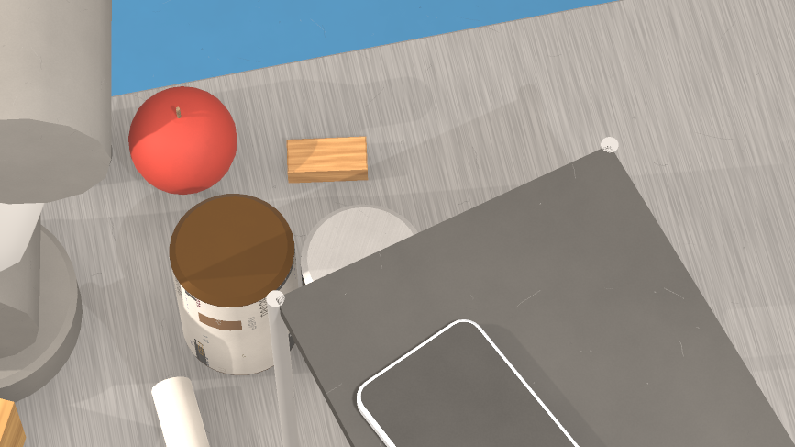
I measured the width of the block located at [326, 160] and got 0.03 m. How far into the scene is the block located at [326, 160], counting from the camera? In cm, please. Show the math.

Real span ≈ 3.0 cm (from the question)
Edge pixels: (326, 137), (327, 180)
Span in the image = √((327 - 326)² + (180 - 137)²) = 43 px
Focal length ≈ 2720 px
Depth = focal length × real span / span in the image = 2720 × 3.0 / 43 = 189.8 cm
